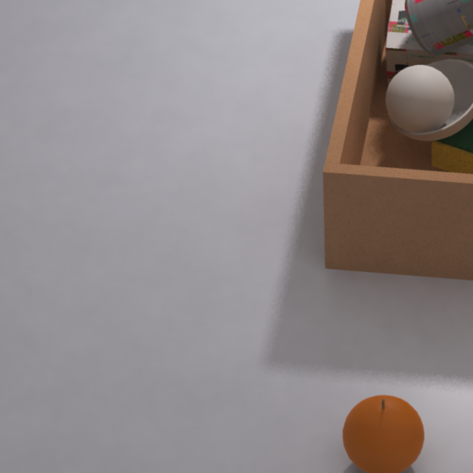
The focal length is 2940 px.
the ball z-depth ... 2.82 metres
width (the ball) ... 0.07 metres
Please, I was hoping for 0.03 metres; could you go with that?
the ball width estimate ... 0.07 metres
